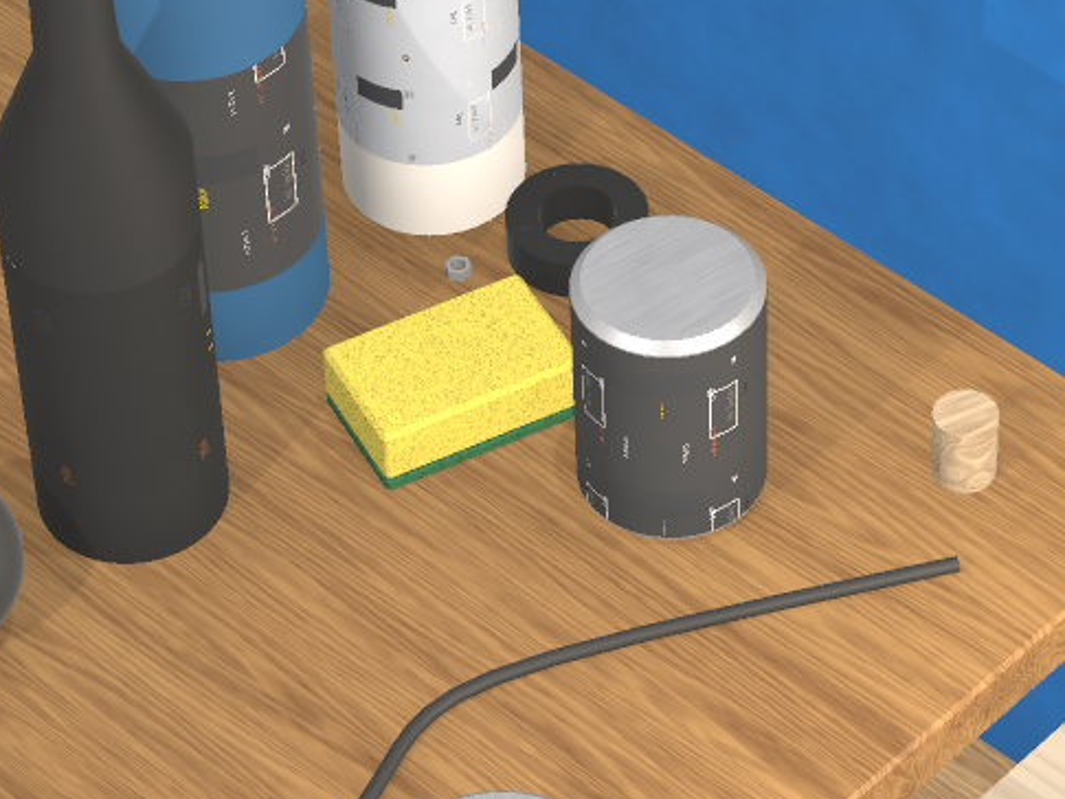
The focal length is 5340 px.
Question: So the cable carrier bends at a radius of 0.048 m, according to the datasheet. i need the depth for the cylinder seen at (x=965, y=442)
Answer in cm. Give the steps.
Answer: Physical size ≈ 4.0 cm
Opposite edges: (965, 389), (965, 492)
Size in pixels = 492 - 389 = 103 px
Distance = focal length · physical size / size in pixels = 5340 · 4.0 / 103 = 207.4 cm
